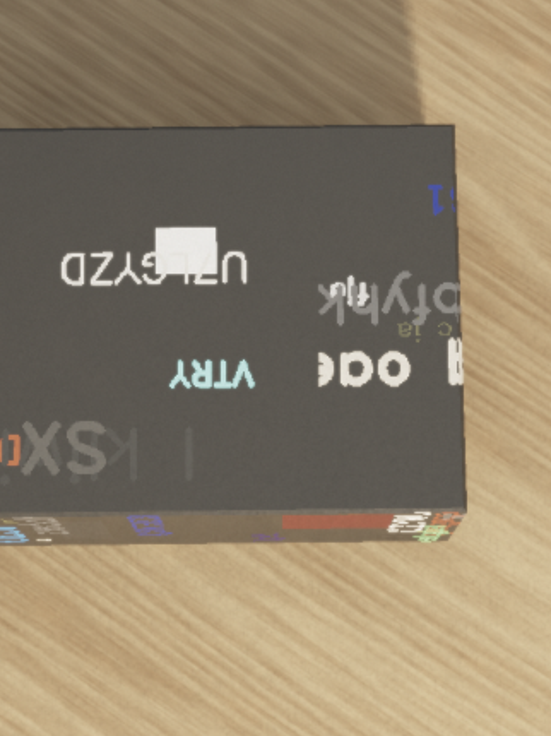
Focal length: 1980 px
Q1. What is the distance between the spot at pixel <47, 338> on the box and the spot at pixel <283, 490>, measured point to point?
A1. 0.055 metres

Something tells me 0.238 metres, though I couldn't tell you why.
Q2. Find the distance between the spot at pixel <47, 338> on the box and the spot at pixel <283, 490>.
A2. 0.055 metres

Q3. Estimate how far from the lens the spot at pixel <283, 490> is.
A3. 0.379 metres

